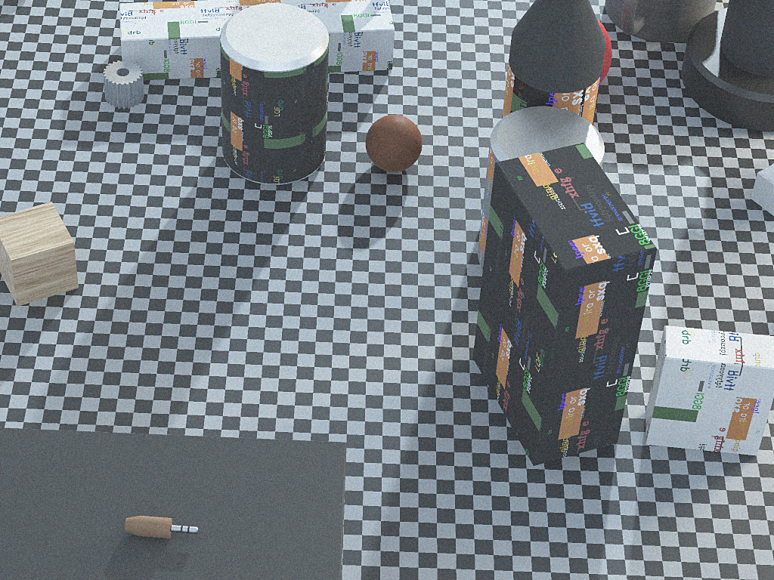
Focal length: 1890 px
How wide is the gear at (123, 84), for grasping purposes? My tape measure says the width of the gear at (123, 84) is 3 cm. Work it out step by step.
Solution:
Actual size ≈ 3.0 cm (given)
So the width is 3.0 cm.
